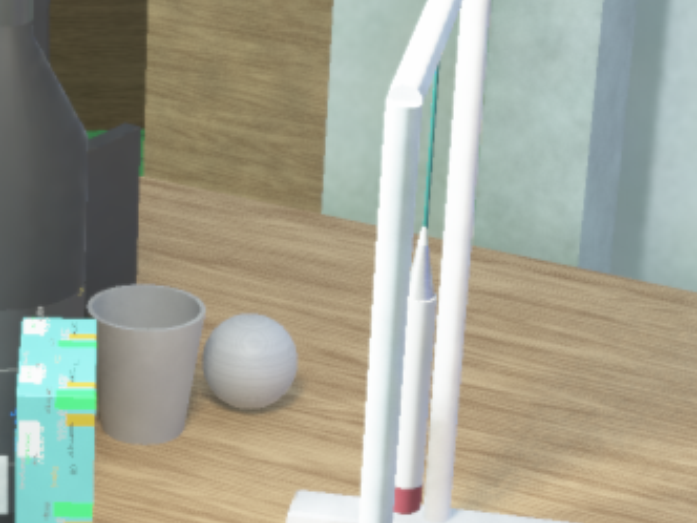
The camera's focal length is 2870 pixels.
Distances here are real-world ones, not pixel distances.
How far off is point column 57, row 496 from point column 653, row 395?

Straight line: 0.52 meters.

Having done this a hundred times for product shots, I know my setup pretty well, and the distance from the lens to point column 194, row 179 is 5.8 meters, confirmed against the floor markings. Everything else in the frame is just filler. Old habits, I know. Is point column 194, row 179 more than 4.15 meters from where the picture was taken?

Yes

